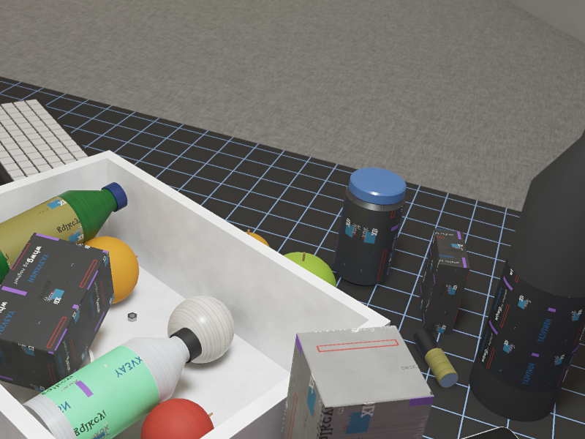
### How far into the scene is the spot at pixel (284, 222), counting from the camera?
1.028 metres

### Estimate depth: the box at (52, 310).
0.654 metres

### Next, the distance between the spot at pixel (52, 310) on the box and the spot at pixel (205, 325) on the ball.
0.149 metres

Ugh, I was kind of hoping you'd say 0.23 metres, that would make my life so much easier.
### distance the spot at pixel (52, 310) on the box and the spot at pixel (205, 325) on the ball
0.149 metres

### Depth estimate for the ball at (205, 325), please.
0.739 metres

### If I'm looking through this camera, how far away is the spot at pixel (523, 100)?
3.296 metres

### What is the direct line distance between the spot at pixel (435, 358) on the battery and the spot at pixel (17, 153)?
0.637 metres

